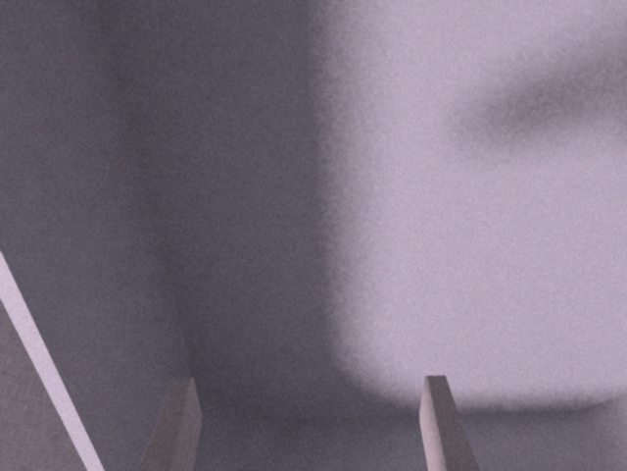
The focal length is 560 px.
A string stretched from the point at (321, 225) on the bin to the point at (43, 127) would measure 107 millimeters.
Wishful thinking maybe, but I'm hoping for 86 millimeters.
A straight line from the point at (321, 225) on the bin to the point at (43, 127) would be 107 millimeters long.
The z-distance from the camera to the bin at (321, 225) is 213 millimeters.
